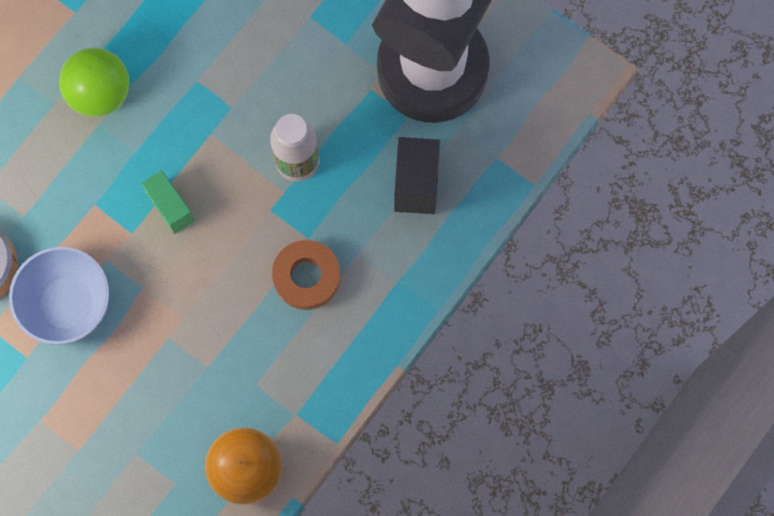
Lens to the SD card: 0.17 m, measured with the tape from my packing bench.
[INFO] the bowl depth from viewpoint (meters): 1.64
